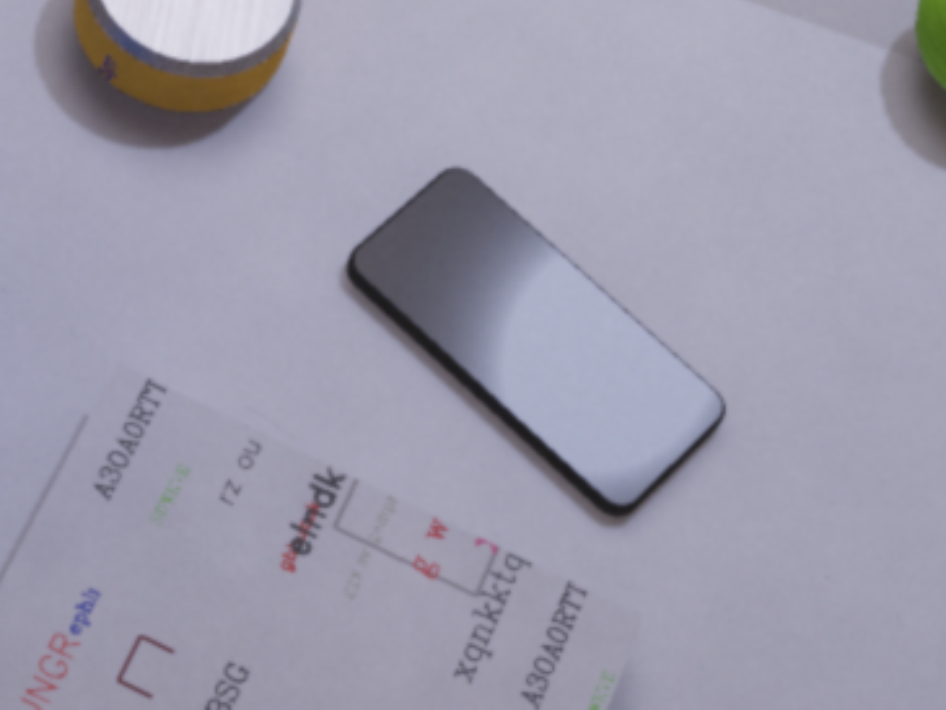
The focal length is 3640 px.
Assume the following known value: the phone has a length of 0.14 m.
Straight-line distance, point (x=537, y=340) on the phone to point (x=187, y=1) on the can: 0.18 m.
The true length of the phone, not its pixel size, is 0.14 m.
